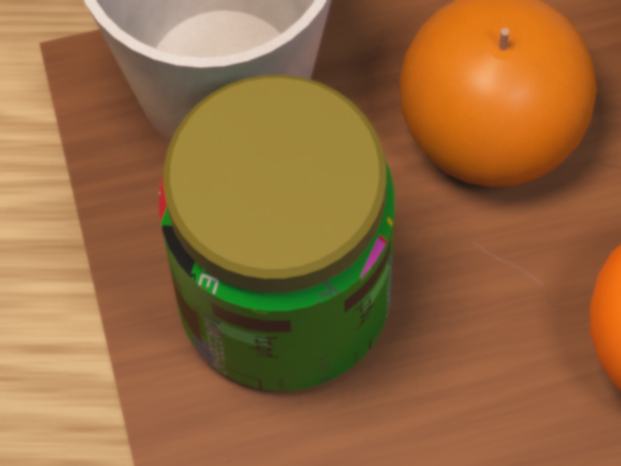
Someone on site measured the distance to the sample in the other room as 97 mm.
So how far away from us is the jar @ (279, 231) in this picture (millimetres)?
622

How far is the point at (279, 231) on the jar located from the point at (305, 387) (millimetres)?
91

